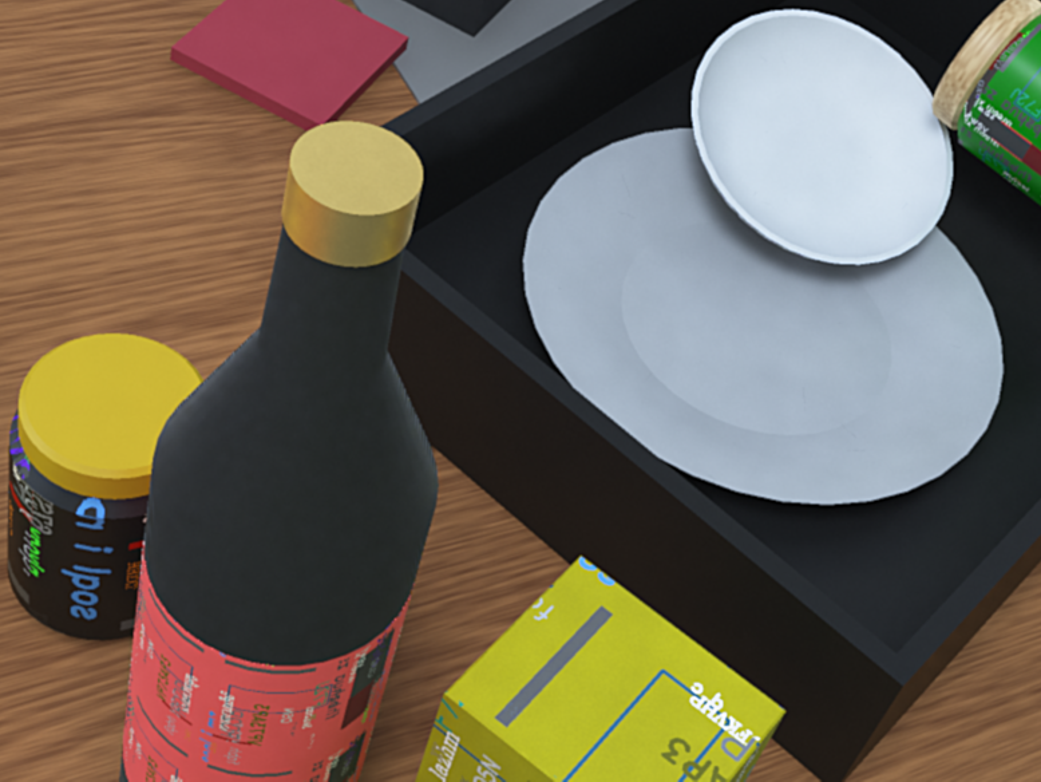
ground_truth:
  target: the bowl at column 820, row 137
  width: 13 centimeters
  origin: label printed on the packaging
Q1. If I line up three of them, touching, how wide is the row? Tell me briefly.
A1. Going by the figure you gave, it's 39 centimeters.

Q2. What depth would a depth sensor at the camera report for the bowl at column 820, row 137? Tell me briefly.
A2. That's 91 centimeters.

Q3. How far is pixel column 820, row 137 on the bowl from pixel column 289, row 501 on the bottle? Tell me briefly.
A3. 47.6 centimeters

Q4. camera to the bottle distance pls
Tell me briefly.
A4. 48.3 centimeters from the camera.

